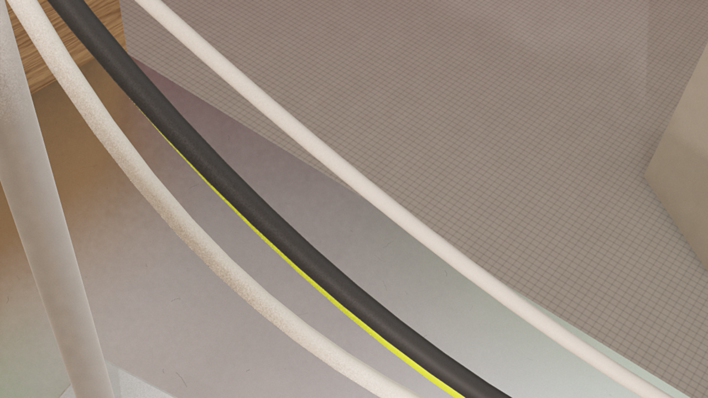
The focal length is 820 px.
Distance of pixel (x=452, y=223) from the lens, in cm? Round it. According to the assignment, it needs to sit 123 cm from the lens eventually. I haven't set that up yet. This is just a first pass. ~169 cm
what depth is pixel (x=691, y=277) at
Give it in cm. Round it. ~164 cm
